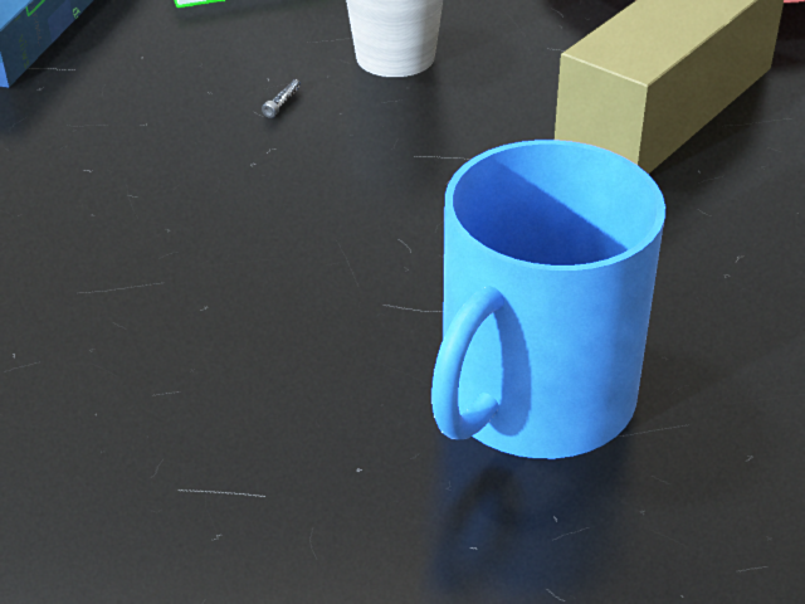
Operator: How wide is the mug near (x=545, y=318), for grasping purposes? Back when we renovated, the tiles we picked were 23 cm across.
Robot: The width of the mug near (x=545, y=318) is 8.2 cm.
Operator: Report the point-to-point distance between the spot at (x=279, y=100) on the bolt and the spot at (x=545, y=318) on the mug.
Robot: As the crow flies, the spot at (x=279, y=100) on the bolt to the spot at (x=545, y=318) on the mug is 30.6 cm.
